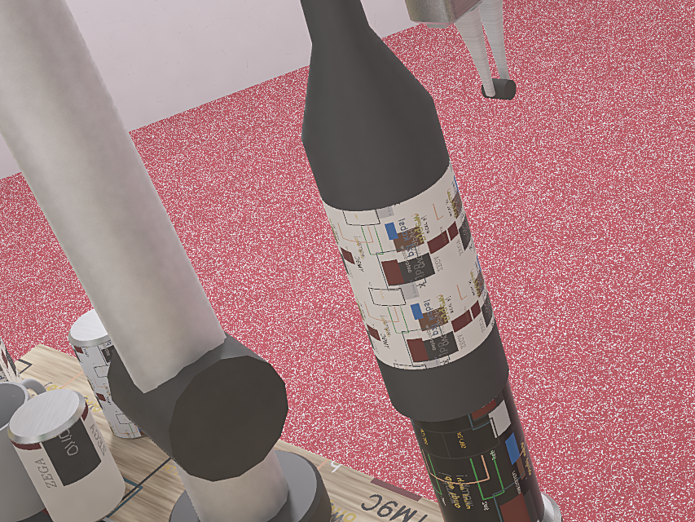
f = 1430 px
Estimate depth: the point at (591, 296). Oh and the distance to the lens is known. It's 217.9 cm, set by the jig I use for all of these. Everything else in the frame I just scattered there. 217.9 cm
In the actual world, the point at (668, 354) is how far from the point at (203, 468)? approx. 127.1 cm
